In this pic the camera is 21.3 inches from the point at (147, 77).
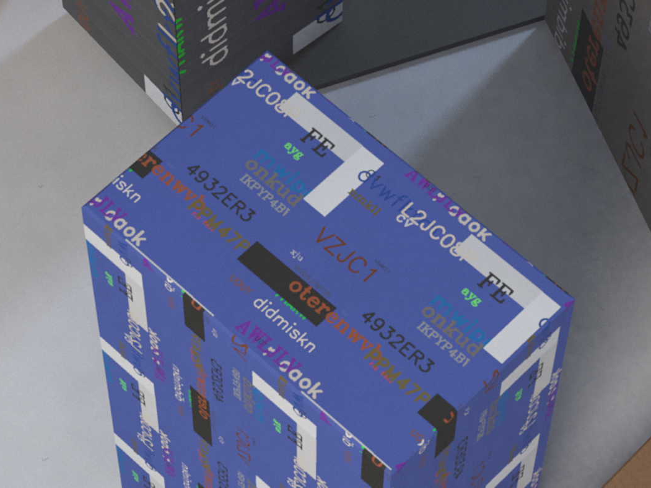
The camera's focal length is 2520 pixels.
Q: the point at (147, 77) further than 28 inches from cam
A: No
